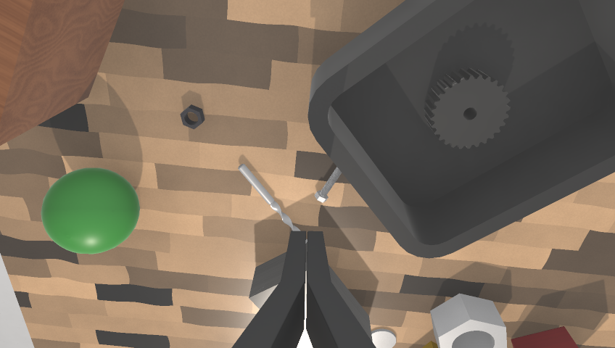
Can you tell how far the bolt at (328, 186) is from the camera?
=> 20.1 cm
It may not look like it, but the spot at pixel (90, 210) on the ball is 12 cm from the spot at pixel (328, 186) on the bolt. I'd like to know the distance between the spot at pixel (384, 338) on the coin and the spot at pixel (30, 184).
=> 24.9 cm
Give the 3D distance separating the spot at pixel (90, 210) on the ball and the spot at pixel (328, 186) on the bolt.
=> 12 cm
